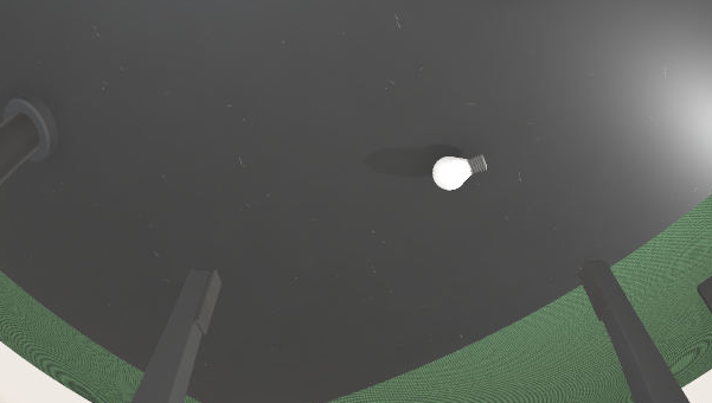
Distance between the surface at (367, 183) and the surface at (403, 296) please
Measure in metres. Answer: 0.194 metres
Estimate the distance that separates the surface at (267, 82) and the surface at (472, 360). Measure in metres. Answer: 1.995 metres
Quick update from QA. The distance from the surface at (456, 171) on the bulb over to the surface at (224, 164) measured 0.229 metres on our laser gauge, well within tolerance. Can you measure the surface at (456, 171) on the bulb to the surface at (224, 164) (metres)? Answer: 0.229 metres
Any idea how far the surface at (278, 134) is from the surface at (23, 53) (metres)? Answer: 0.321 metres
